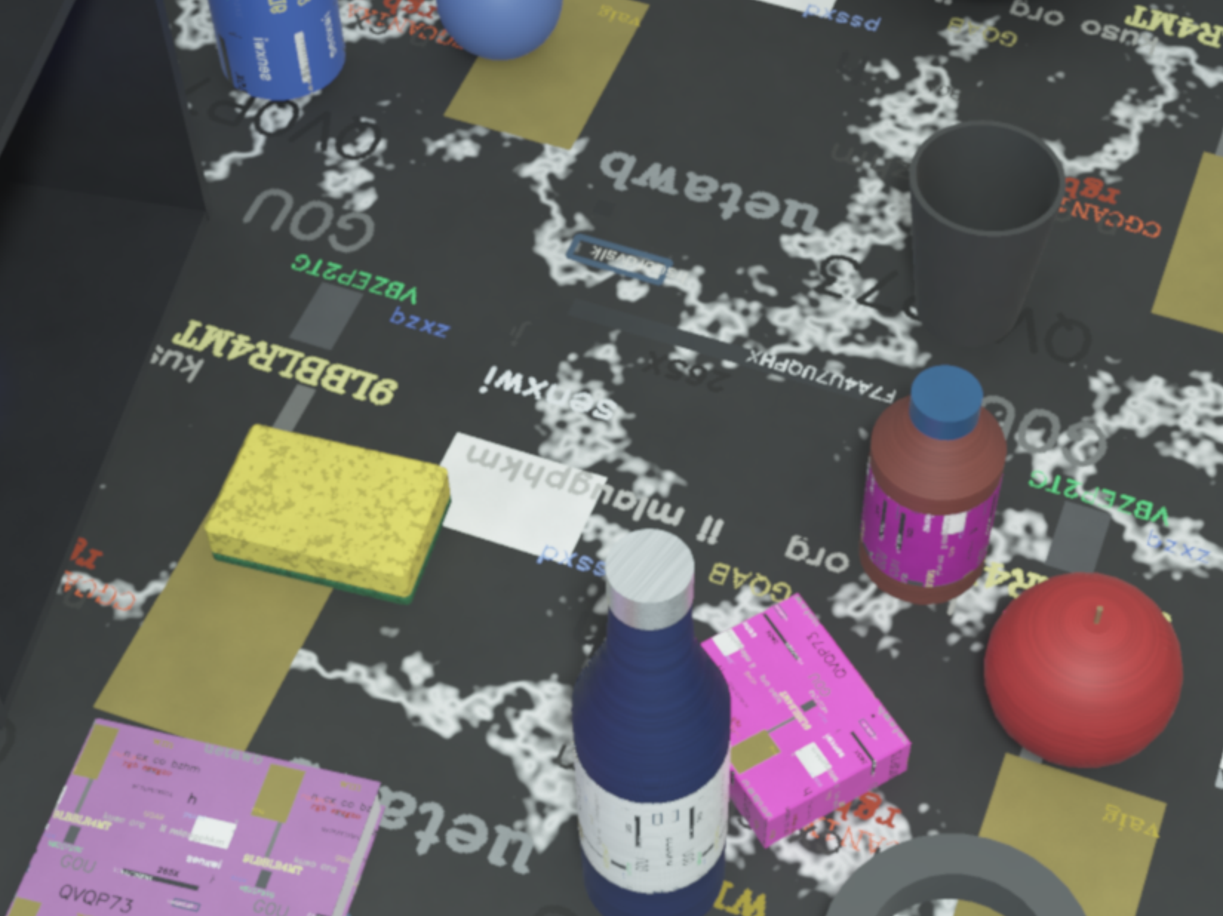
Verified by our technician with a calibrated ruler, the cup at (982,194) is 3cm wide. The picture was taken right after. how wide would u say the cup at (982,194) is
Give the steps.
Actual size = 3.0 cm (from the question)
There's nothing to calculate: the width is 3.0 cm.
